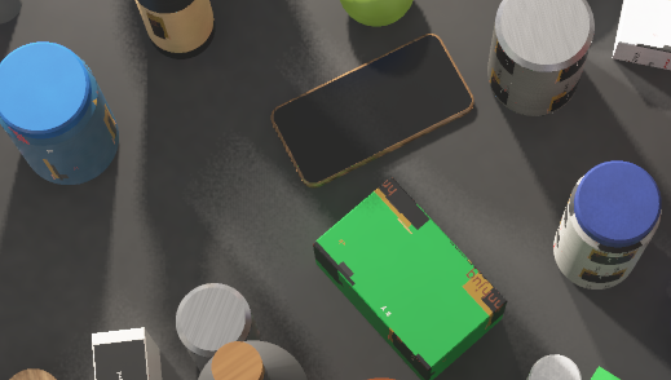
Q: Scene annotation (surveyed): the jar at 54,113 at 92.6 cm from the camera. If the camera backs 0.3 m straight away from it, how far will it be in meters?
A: 1.226
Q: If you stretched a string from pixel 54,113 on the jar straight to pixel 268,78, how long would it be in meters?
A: 0.157
